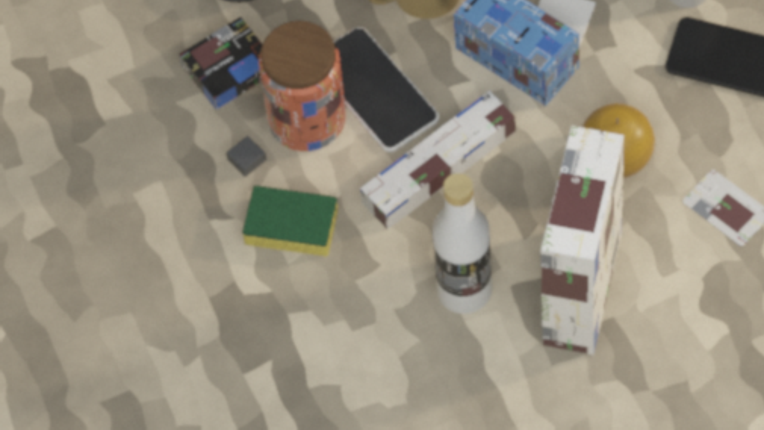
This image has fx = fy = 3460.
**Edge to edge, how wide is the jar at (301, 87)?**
0.08 meters

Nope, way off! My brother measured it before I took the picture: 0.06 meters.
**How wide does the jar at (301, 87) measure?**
0.06 meters

